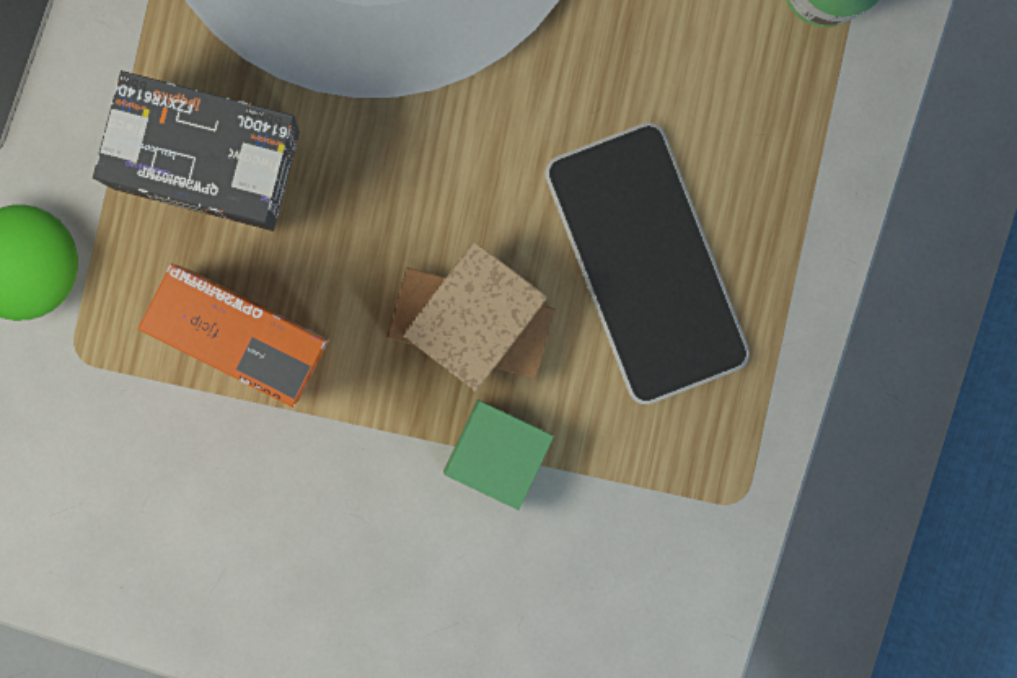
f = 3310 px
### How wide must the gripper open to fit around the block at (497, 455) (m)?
0.05 meters.

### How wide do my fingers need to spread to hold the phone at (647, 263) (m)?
0.07 meters.

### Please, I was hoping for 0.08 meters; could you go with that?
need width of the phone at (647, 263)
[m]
0.07 meters.

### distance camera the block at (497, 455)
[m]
1.87 meters.

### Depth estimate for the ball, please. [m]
1.86 meters.

